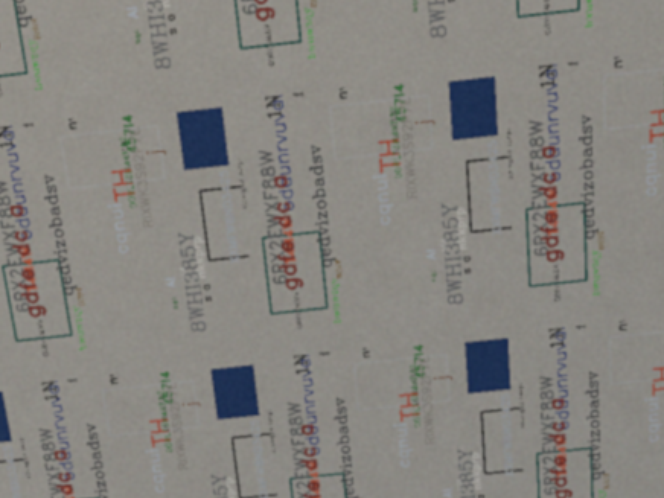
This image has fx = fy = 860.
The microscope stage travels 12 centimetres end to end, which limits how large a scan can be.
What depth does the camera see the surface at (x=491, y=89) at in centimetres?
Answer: 18.8 centimetres
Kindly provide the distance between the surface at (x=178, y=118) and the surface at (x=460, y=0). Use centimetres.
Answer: 6.5 centimetres
